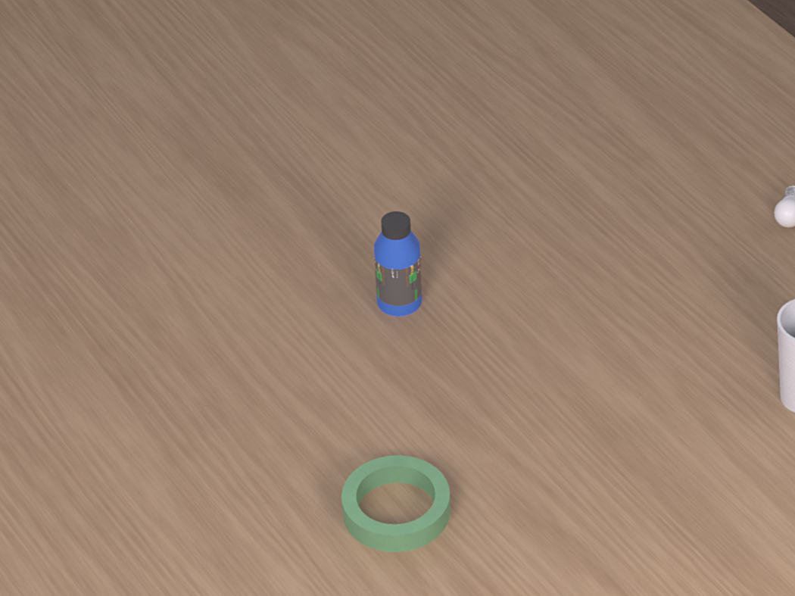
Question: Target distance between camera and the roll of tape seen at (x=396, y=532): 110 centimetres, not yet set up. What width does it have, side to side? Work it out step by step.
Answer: Distance ≈ 253.5 cm
Opposite edges: (342, 506), (449, 500)
Span in pixels = √((449 - 342)² + (506 - 500)²) = 107 px
Focal length ≈ 2650 px
Actual span = distance × span in pixels / focal length = 253.5 × 107 / 2650 = 10.2 cm
